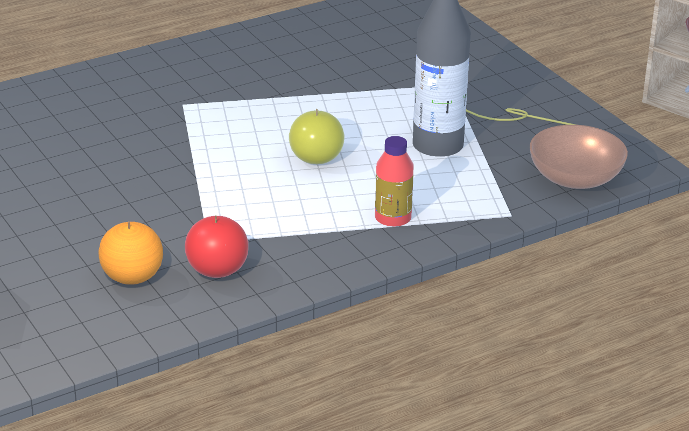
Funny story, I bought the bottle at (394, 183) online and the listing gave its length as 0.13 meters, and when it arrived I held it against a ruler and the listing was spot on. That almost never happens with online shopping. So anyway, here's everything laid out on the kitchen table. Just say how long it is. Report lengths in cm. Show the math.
True span = 13.0 cm (from the question)
Answer: 13.0 cm
